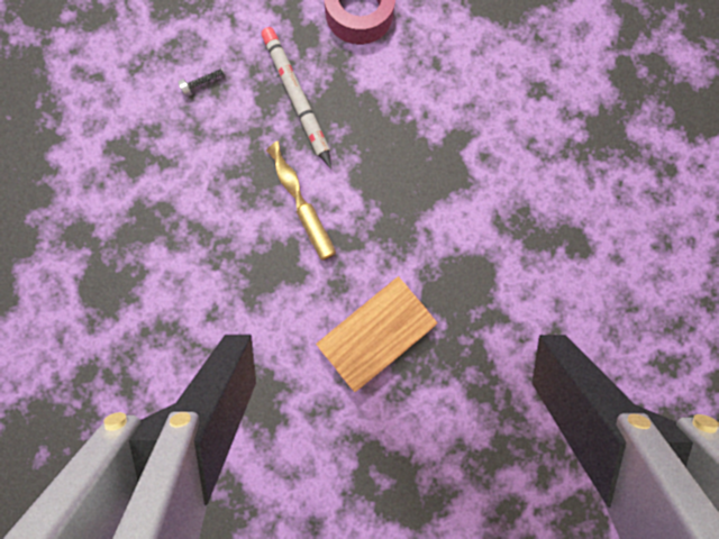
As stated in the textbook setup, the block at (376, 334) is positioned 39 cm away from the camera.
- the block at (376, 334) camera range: 39 cm
